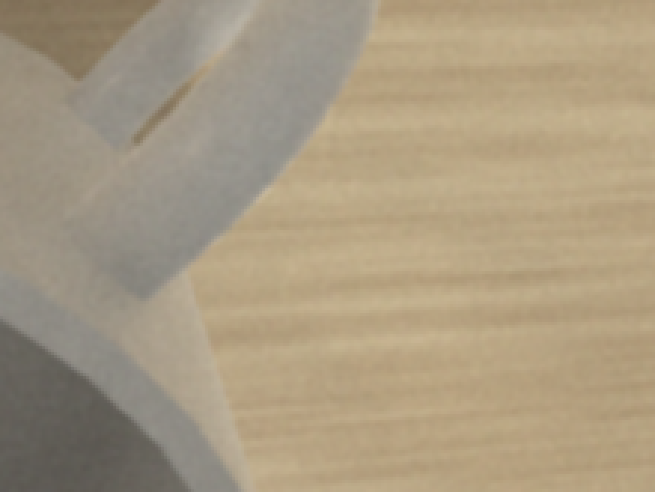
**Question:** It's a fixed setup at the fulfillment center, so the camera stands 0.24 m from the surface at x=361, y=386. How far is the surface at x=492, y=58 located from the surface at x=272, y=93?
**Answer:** 0.126 m

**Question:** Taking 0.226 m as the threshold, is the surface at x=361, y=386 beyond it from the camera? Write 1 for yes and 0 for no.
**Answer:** 1

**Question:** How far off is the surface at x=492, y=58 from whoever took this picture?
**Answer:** The depth is 0.225 m.

